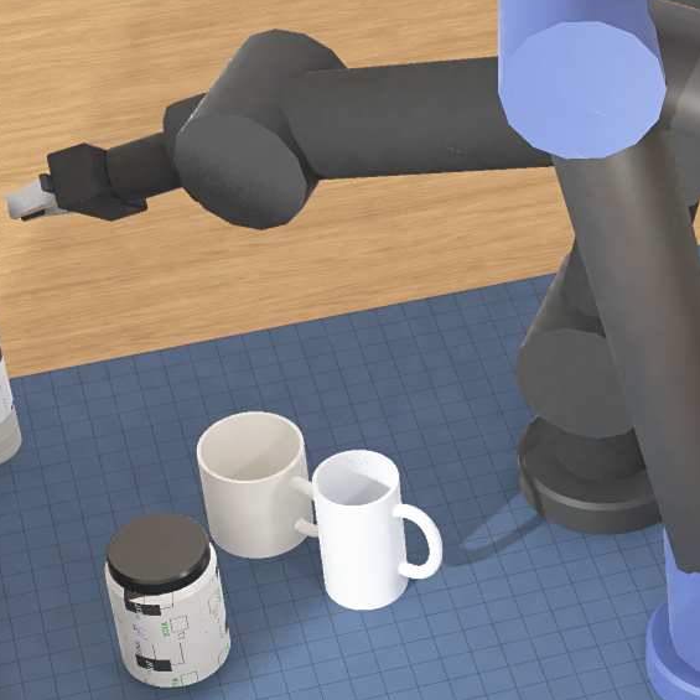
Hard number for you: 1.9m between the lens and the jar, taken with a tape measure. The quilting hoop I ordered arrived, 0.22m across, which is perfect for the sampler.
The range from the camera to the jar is 1.9m.
